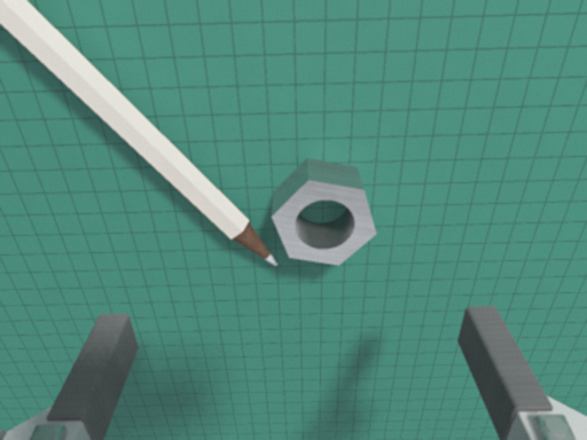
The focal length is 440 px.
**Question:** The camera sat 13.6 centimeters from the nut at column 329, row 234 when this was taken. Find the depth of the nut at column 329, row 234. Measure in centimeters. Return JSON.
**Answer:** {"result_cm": 13.6}

